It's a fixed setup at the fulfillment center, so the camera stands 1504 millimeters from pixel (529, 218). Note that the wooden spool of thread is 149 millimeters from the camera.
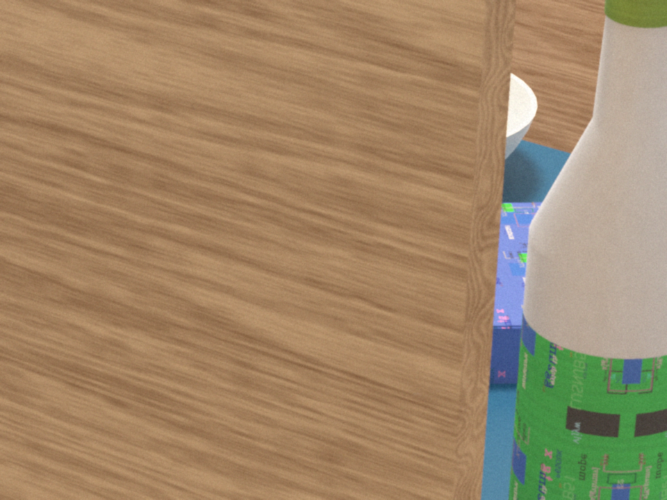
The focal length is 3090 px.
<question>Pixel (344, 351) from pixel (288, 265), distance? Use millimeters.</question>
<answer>30 millimeters</answer>
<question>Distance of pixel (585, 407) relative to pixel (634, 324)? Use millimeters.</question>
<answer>40 millimeters</answer>
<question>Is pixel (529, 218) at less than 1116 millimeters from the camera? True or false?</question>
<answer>false</answer>
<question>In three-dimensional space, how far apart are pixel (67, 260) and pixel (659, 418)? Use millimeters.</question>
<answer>299 millimeters</answer>
